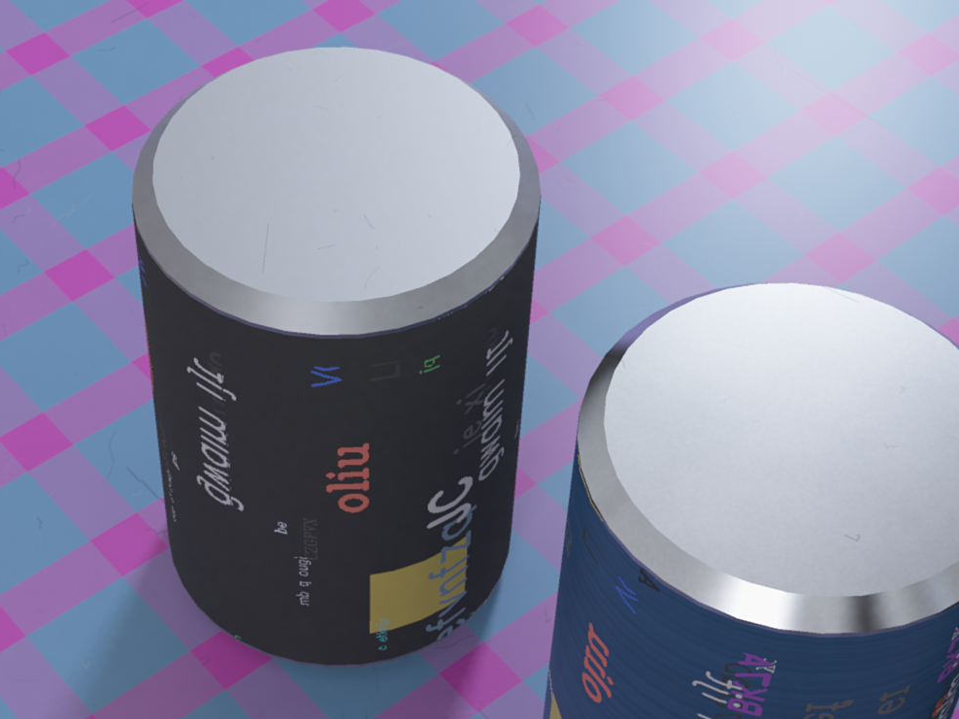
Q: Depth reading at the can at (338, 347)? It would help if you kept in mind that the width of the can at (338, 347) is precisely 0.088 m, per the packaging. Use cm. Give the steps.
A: Actual span = 8.8 cm (as stated)
Endpoints: (148, 357), (526, 357)
Span in pixels = 526 - 148 = 378 px
Focal length: about 2210 px
Depth = focal length * actual span / span in pixels = 2210 * 8.8 / 378 = 51.4 cm
